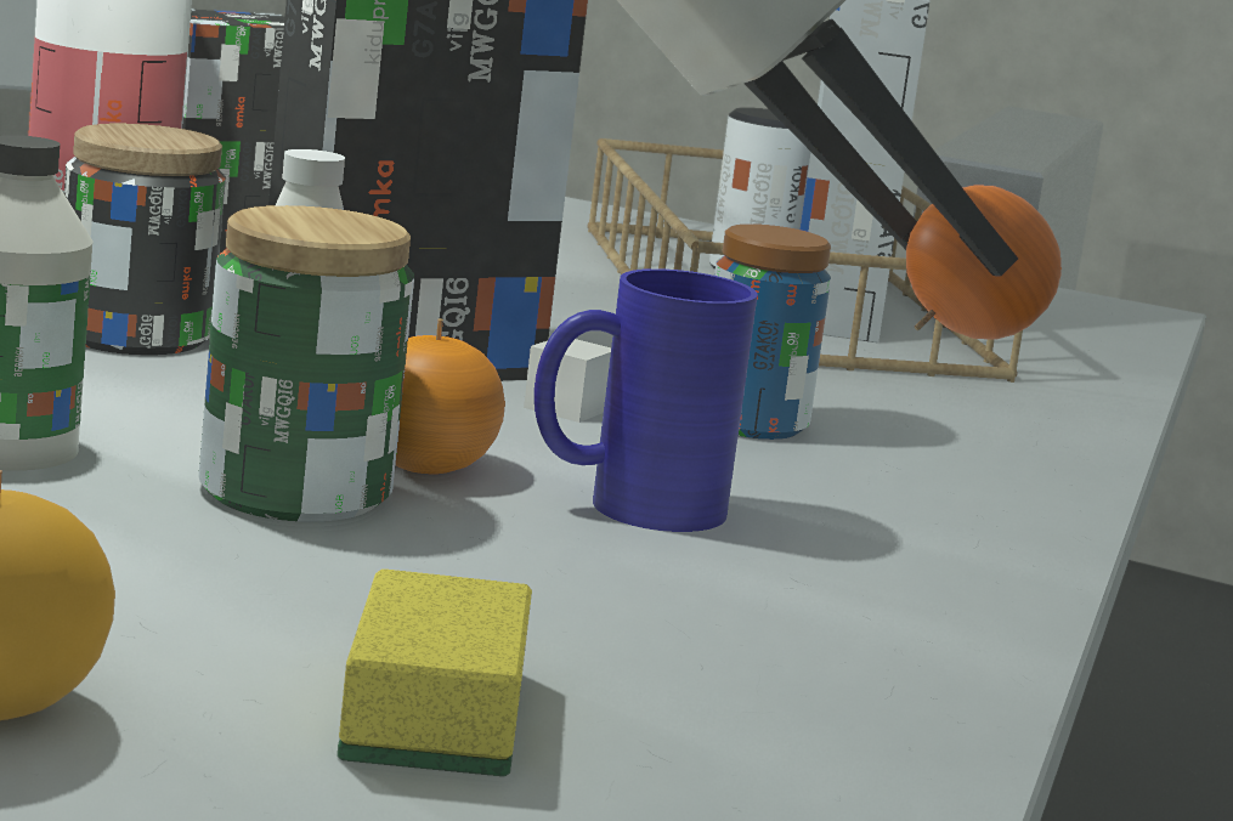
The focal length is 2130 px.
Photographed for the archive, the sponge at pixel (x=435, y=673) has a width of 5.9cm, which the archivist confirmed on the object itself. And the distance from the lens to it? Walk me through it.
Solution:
Actual span = 5.9 cm (your figure)
Edge pixels: (346, 662), (520, 681)
Span in the image = sqrt((520 - 346)**2 + (681 - 662)**2) = 175 px
Depth = focal length * actual span / span in the image = 2130 * 5.9 / 175 = 71.8 cm
